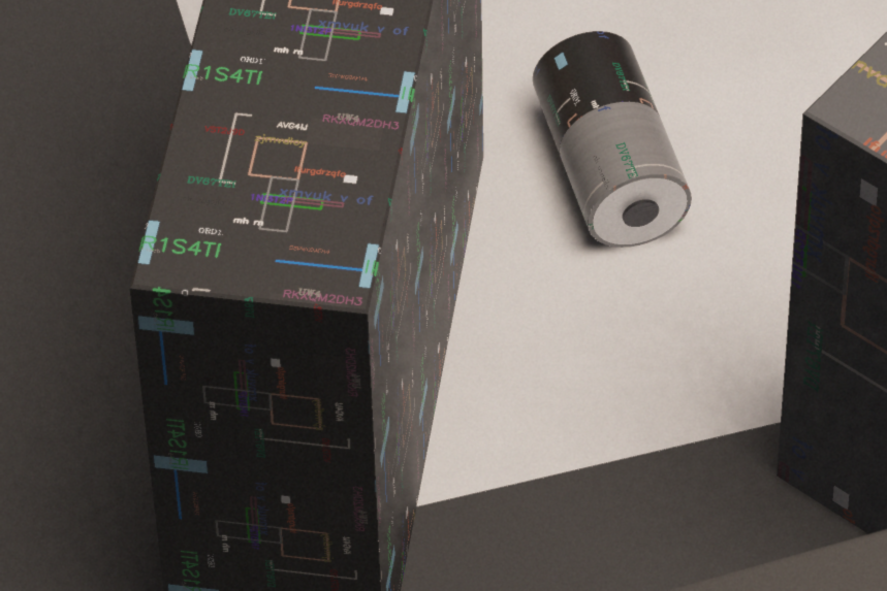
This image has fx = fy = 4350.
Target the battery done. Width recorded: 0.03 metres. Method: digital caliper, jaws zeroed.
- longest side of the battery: 0.06 metres.
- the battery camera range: 1.23 metres.
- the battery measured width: 0.03 metres.
